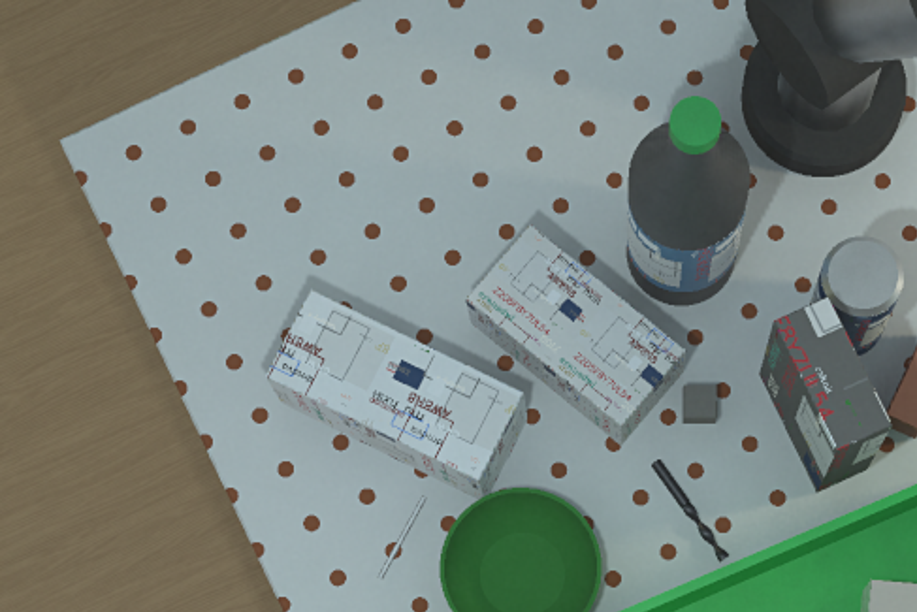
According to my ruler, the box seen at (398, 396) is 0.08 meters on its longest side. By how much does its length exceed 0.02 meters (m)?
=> 0.06 meters.
